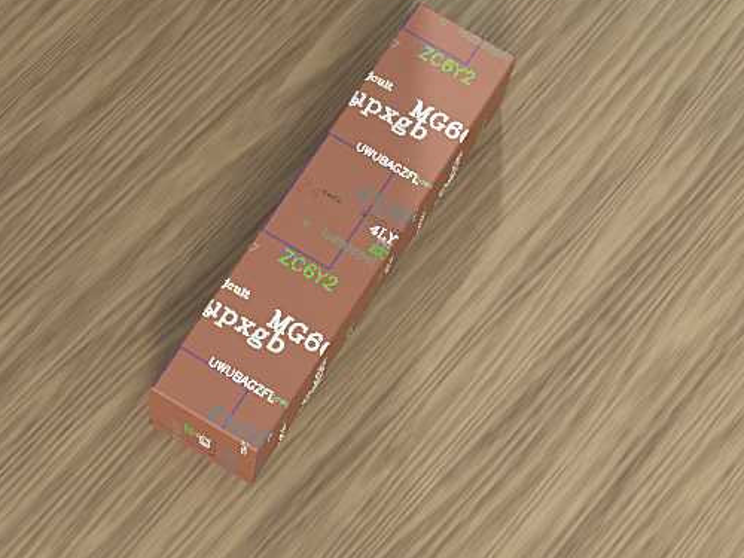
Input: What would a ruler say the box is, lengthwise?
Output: 192 mm.
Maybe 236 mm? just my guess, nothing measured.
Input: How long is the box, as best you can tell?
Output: 192 mm.
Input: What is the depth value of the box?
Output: 734 mm.
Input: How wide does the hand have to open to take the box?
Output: 49 mm.
